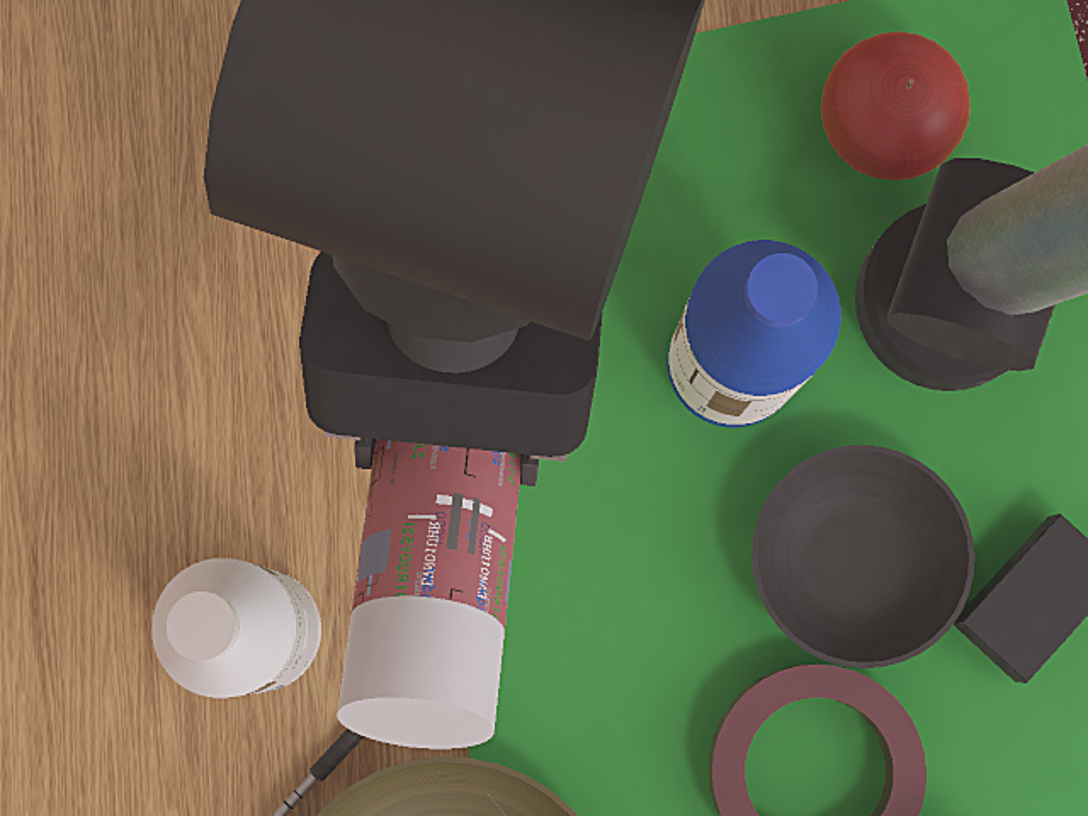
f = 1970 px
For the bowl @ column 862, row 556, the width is 11.4 cm.
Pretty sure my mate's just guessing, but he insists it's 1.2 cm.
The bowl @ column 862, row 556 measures 11.4 cm across.
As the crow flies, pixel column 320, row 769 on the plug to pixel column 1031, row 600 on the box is 37.8 cm.
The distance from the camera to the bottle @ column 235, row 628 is 85.9 cm.
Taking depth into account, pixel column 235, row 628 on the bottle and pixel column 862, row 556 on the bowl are 35.3 cm apart.
